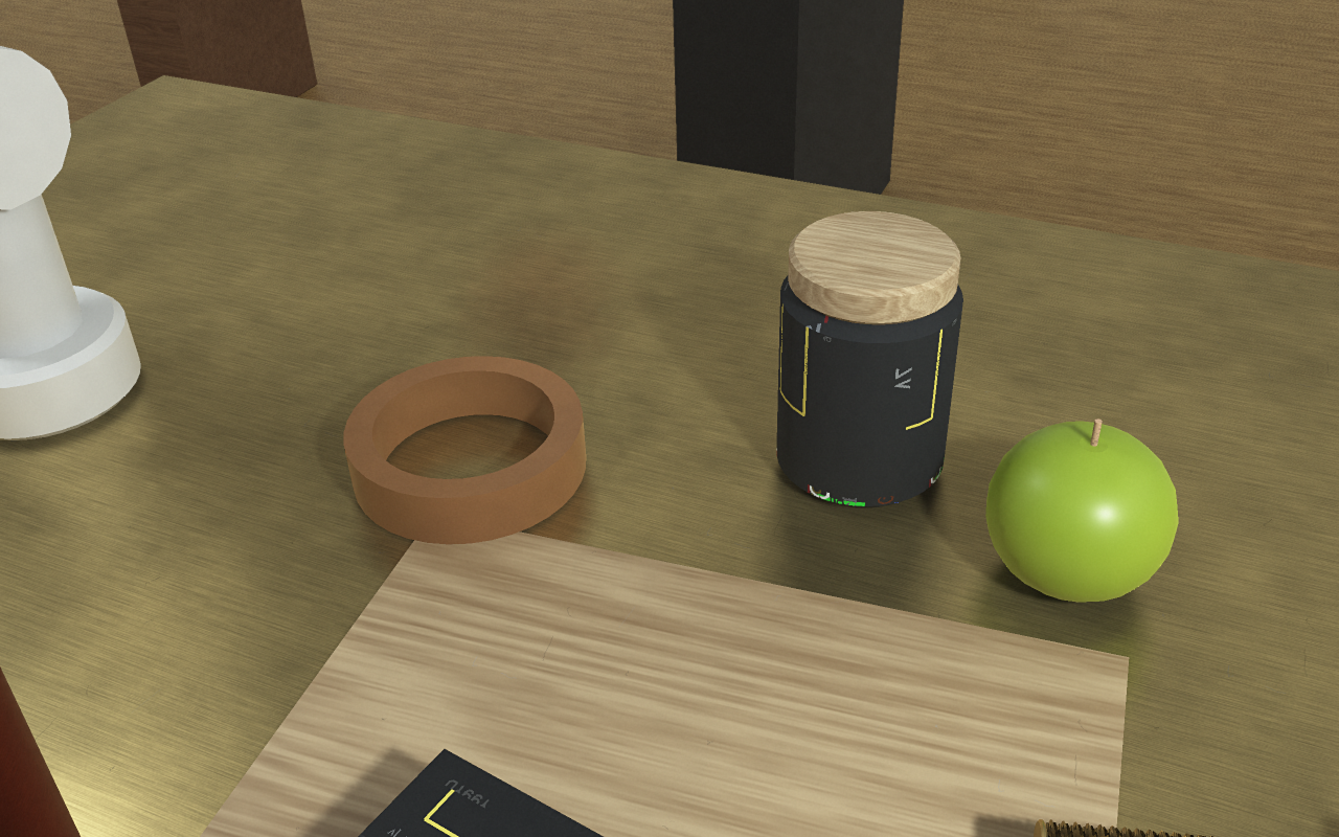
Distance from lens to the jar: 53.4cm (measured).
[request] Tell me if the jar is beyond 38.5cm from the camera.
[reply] yes
